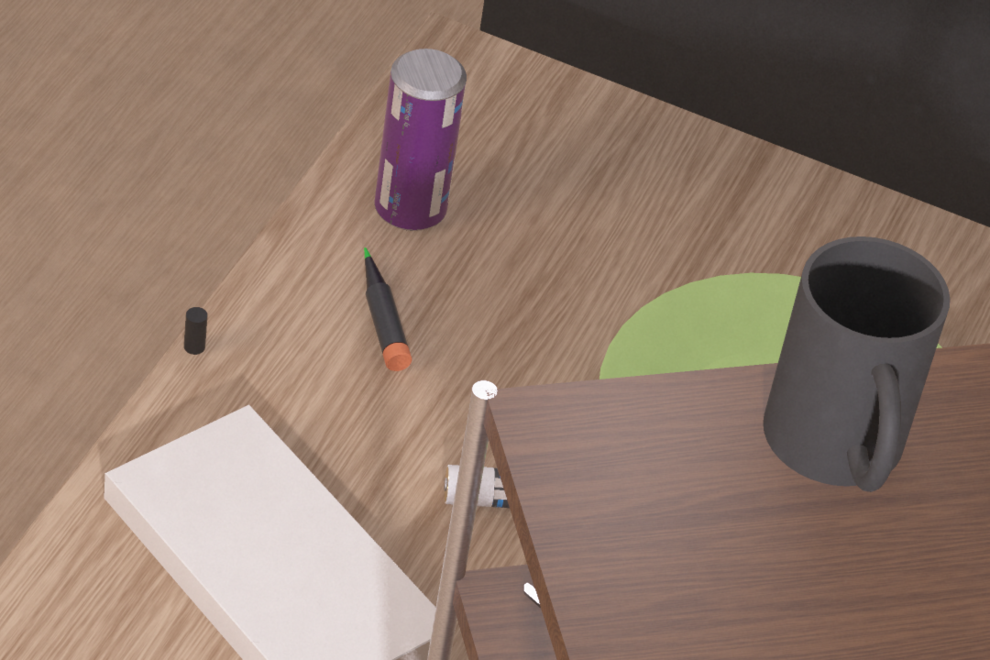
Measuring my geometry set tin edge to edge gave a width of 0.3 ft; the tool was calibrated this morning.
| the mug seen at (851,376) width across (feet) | 0.2 |
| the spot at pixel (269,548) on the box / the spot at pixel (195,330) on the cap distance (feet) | 0.7 |
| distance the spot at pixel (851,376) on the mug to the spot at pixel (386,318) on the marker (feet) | 2.4 |
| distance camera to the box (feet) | 6.4 |
